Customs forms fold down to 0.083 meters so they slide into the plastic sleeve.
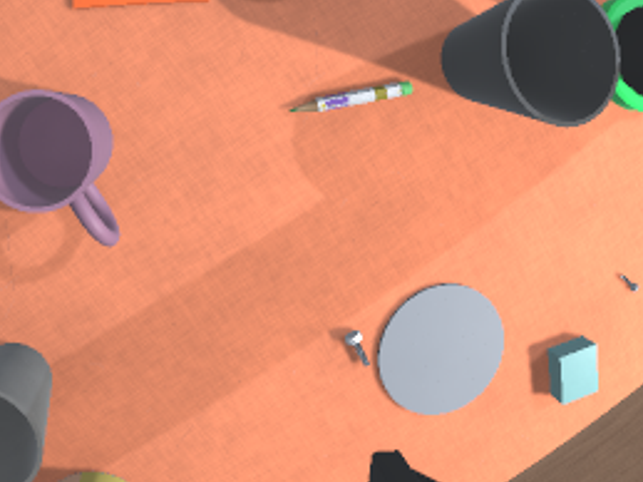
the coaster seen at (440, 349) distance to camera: 0.492 meters
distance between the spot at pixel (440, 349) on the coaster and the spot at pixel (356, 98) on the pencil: 0.191 meters
